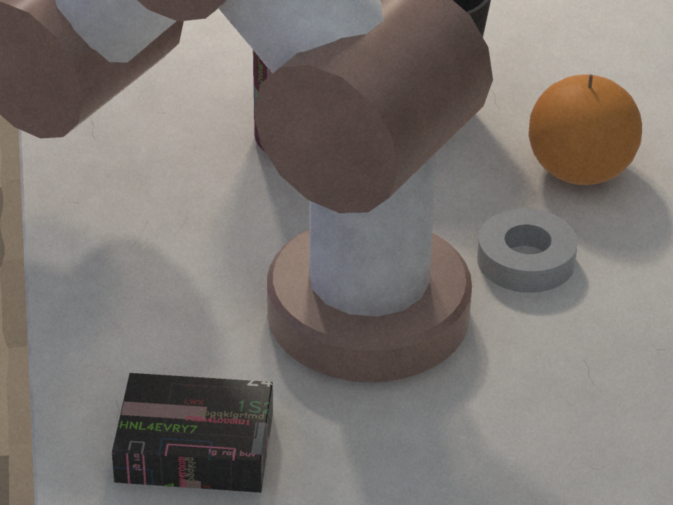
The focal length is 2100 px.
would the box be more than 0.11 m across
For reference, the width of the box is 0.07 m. Nope.
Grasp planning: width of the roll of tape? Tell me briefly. 0.05 m
